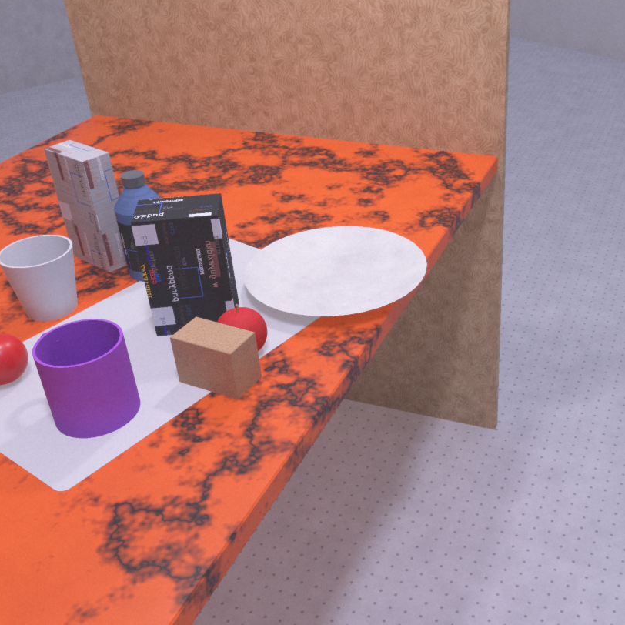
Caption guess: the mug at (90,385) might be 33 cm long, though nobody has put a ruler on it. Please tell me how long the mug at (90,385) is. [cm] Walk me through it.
Distance from the camera ≈ 87.3 cm
Opposite edges: (70, 322), (107, 433)
Size in the image = √((107 − 70)² + (433 − 322)²) = 117 px
Focal length ≈ 820 px
Actual size = distance from the camera × size in the image / focal length = 87.3 × 117 / 820 = 12.5 cm
